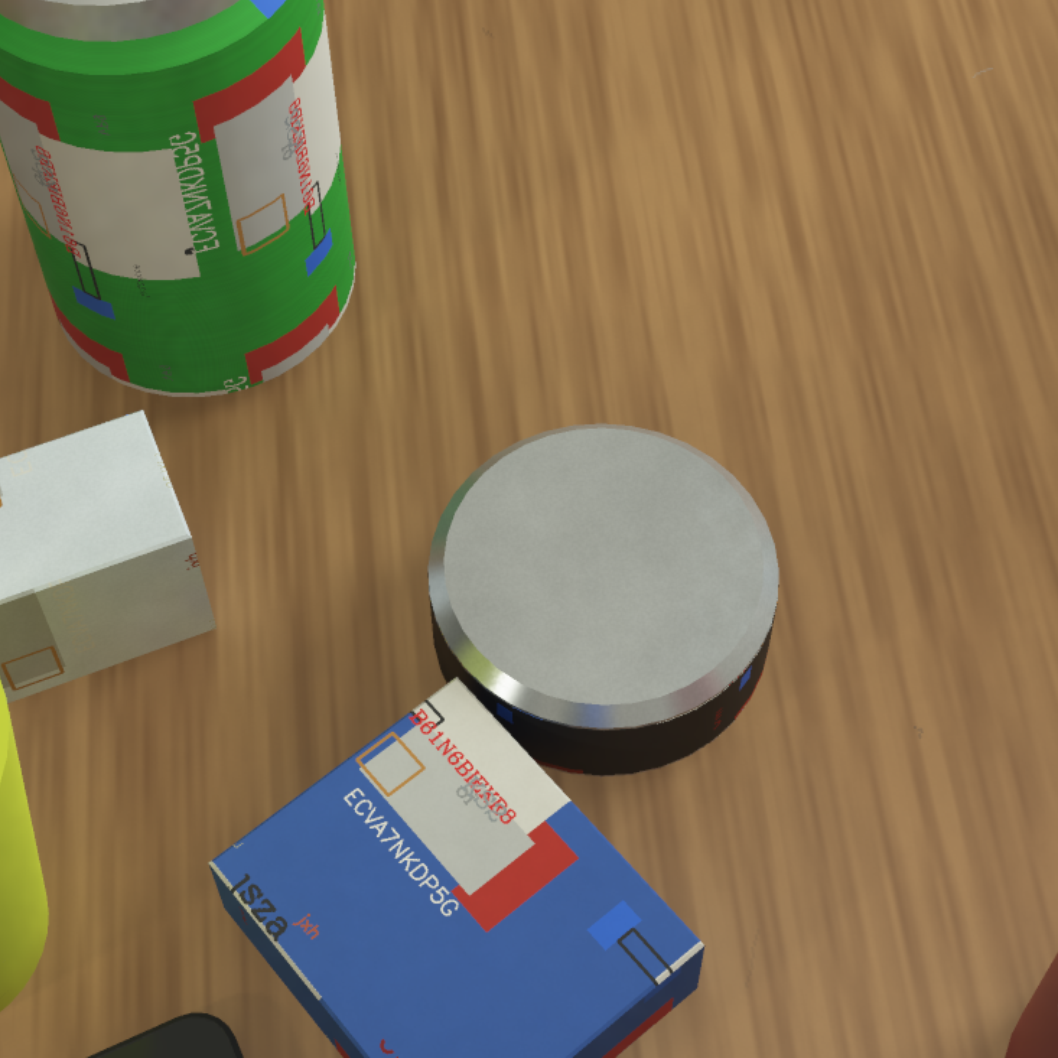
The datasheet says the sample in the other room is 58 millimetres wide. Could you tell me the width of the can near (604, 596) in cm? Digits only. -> 8.3
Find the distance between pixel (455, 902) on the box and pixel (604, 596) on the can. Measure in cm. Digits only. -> 8.2
